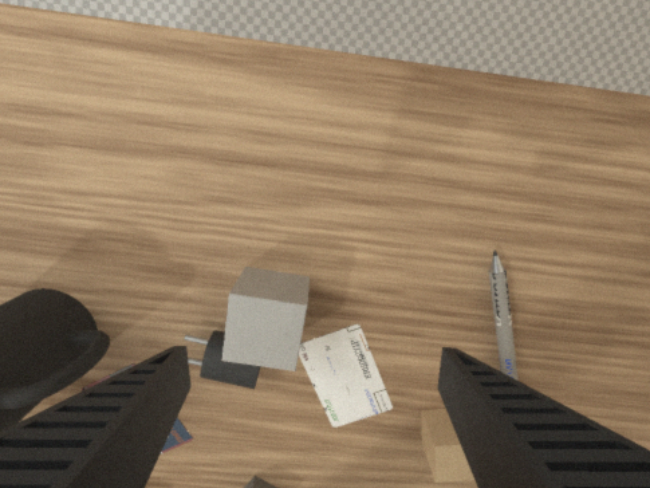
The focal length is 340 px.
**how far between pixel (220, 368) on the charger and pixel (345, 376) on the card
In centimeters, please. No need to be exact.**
10

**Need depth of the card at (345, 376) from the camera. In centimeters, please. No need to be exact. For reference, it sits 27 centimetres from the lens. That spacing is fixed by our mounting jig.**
27

